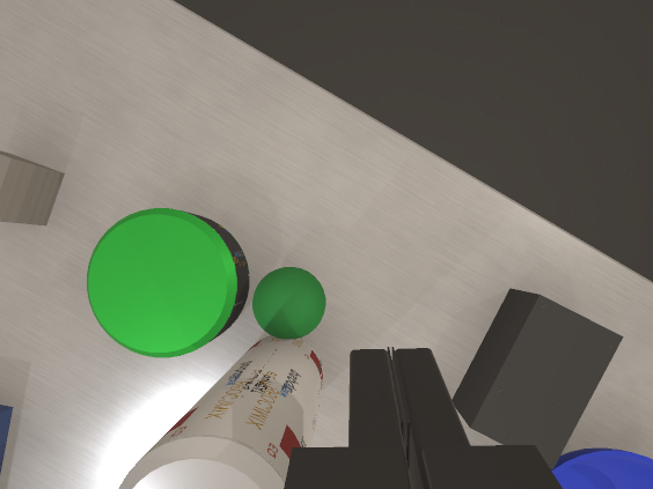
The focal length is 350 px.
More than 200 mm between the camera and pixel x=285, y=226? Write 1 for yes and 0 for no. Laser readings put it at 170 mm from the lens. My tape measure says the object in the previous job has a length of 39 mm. 0
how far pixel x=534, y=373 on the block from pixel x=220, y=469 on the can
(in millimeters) 127 mm
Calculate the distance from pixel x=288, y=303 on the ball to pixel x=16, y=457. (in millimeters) 164 mm
